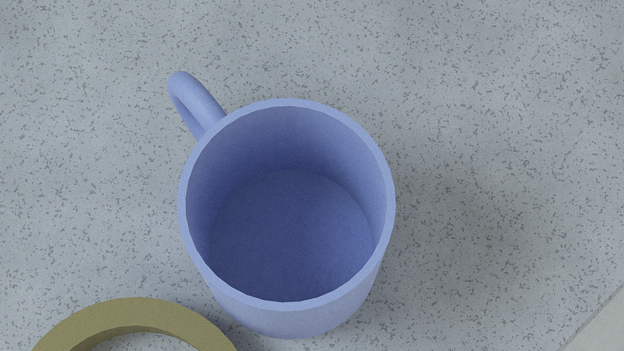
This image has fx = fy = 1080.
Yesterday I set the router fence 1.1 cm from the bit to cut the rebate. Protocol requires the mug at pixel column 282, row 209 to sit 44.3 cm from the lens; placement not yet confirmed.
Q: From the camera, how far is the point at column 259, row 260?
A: 45.4 cm
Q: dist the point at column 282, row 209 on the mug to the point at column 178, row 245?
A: 4.7 cm
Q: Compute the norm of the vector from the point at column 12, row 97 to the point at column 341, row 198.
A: 15.2 cm
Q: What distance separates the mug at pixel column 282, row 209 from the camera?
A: 46 cm
